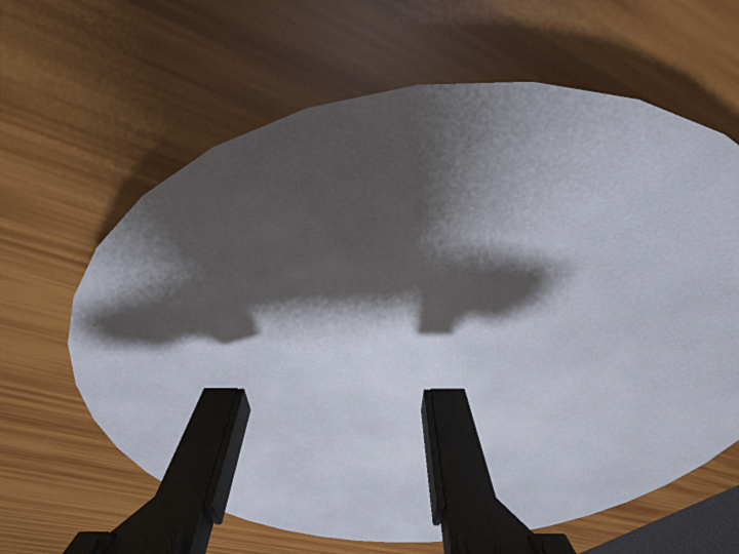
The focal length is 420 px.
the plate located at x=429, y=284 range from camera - 12.2 cm
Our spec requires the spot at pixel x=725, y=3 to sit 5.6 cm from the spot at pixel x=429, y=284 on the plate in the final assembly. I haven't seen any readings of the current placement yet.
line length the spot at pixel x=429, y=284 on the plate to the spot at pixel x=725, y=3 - 8.6 cm
